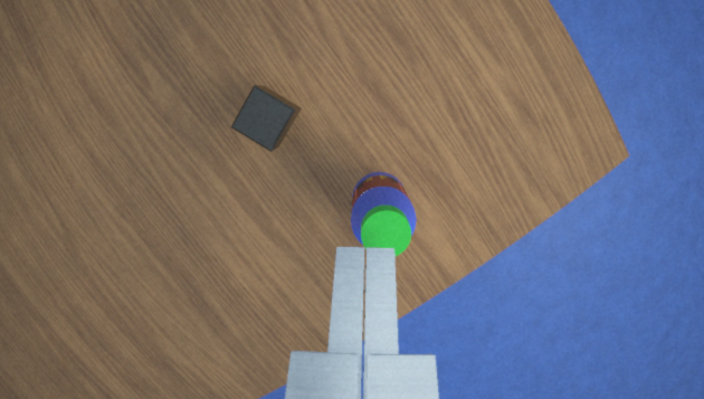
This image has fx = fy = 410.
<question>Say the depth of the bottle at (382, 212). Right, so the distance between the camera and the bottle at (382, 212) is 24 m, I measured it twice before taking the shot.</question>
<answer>That 24 m doesn't fit this picture. I'd estimate 24.1 cm.</answer>
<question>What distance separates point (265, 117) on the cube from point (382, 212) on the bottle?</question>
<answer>10.9 cm</answer>
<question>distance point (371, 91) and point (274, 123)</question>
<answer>8 cm</answer>
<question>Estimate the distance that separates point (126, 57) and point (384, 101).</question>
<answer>22.2 cm</answer>
